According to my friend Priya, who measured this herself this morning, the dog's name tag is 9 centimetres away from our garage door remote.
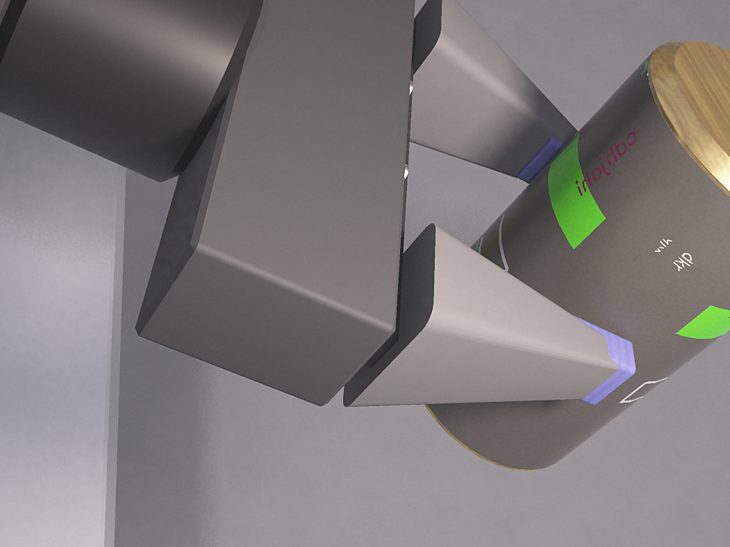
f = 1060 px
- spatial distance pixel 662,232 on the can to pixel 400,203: 6.3 centimetres
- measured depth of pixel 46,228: 68 centimetres
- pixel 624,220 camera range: 25.2 centimetres
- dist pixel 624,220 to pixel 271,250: 9.2 centimetres
